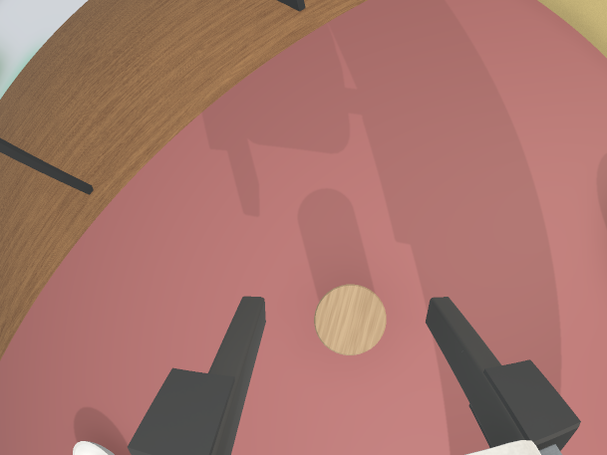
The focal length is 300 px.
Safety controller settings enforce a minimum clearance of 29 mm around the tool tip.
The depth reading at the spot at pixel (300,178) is 204 mm.
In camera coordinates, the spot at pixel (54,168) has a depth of 1137 mm.
